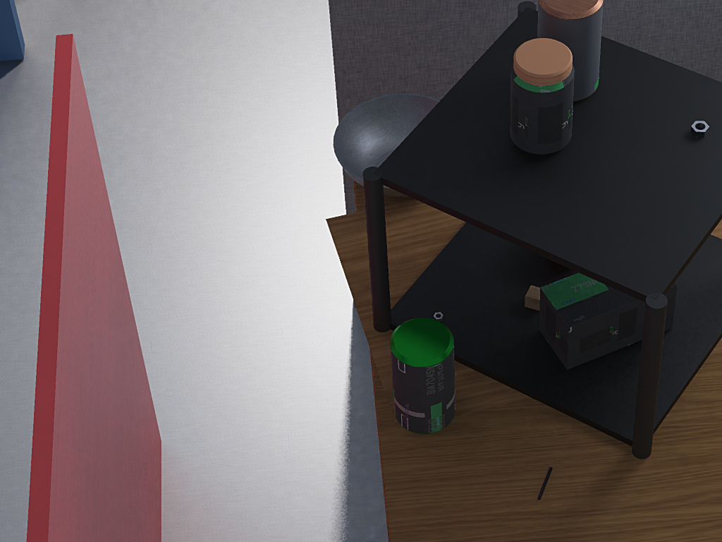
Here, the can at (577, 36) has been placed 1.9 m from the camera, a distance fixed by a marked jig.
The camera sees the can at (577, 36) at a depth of 1.9 m.
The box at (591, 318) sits 2 m from the camera.
